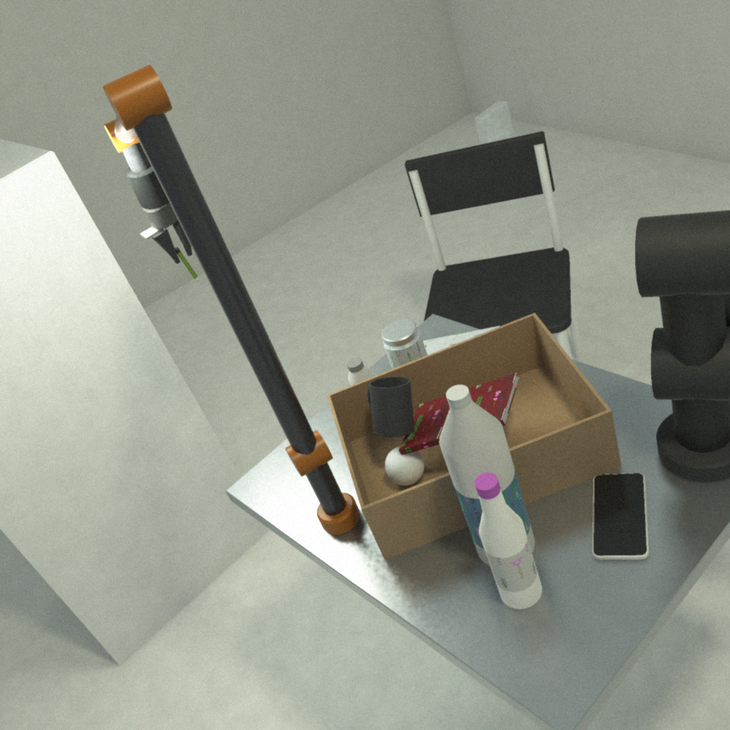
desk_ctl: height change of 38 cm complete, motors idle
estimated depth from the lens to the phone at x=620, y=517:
119.1 cm
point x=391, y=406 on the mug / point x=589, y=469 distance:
32.6 cm
